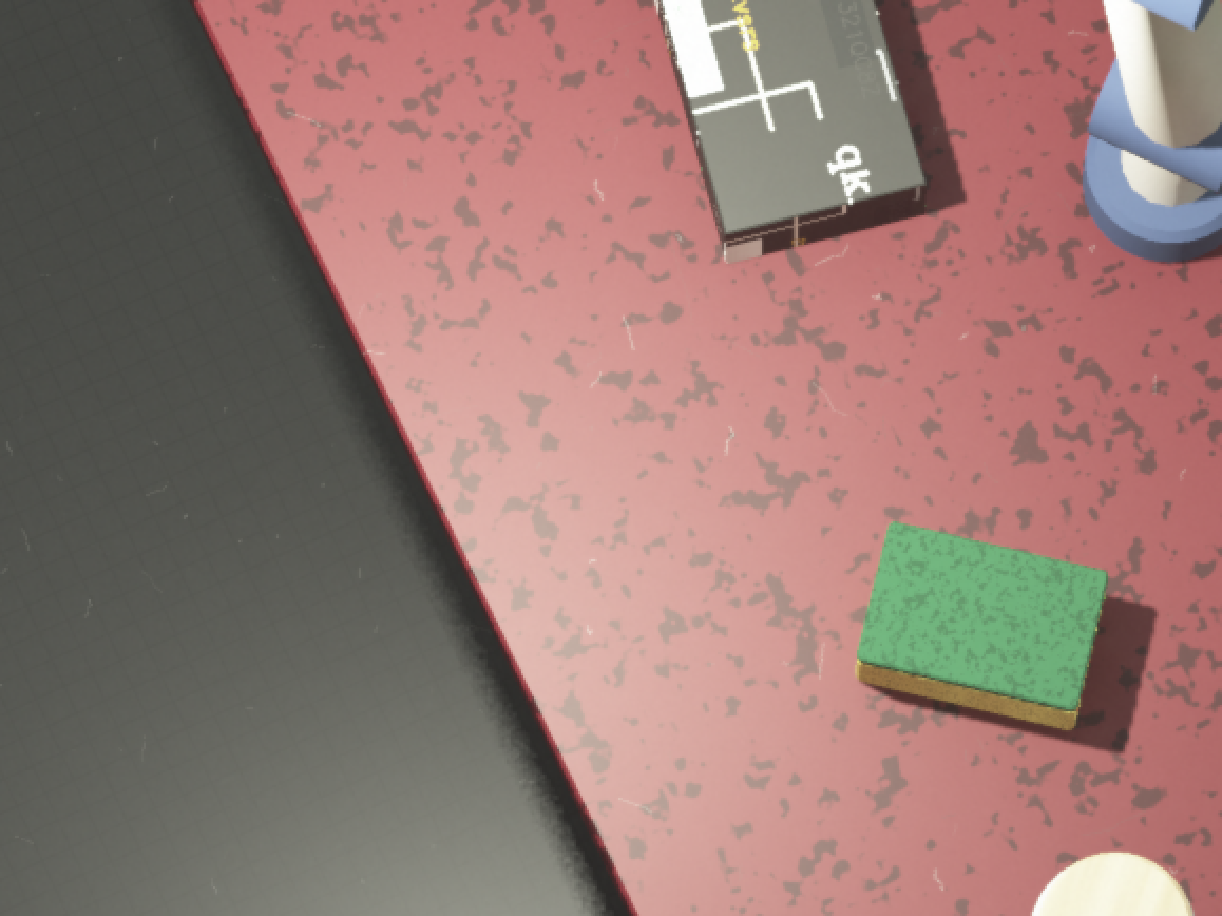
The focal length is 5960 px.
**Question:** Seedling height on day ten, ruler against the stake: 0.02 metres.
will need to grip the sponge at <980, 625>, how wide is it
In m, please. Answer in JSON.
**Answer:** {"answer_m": 0.07}

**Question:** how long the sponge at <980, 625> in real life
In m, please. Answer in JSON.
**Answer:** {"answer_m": 0.09}

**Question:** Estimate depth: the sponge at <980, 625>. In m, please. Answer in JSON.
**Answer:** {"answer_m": 2.44}

